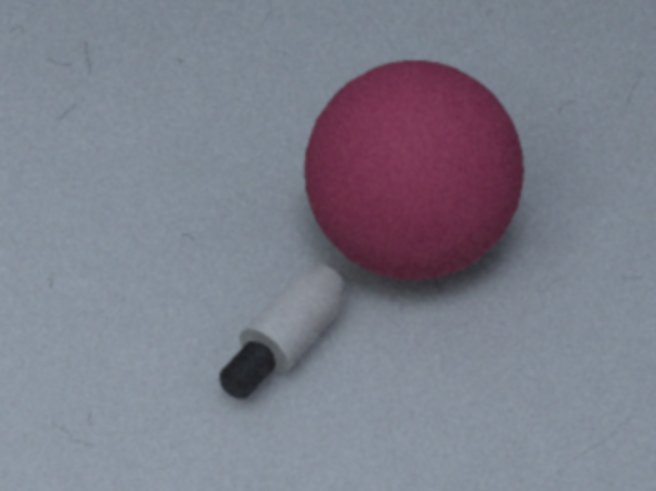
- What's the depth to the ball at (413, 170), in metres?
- The ball at (413, 170) sits about 0.457 meters away.
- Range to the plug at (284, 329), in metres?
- It's roughly 0.468 meters from the lens.
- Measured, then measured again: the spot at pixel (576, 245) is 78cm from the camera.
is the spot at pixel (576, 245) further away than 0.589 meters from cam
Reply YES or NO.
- YES.
